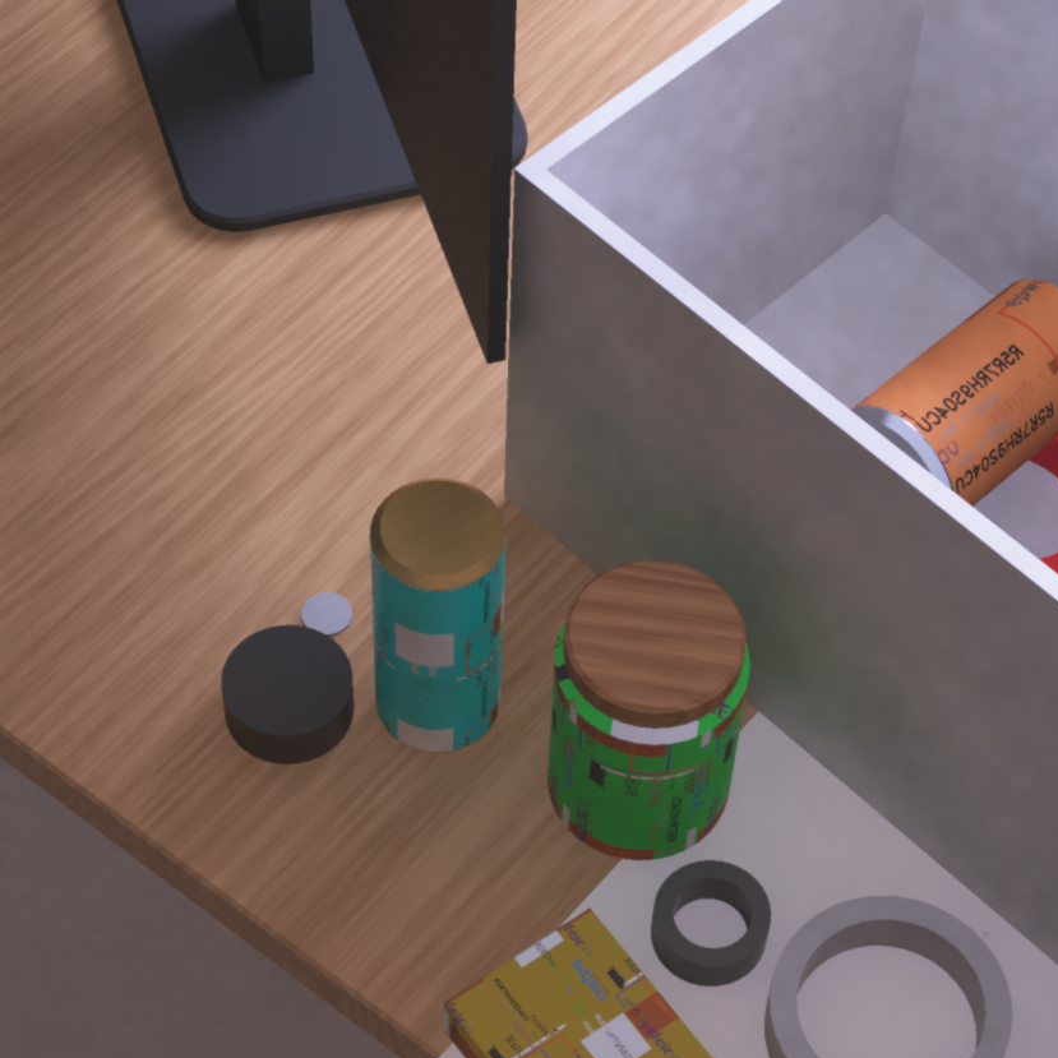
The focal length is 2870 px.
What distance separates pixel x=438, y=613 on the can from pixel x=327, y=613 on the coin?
roughly 14.1cm
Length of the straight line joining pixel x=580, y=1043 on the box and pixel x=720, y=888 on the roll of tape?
It's about 9.8cm.
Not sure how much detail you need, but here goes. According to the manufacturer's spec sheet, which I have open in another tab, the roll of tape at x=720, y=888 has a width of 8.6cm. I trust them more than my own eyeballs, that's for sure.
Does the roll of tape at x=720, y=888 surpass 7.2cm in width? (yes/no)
yes
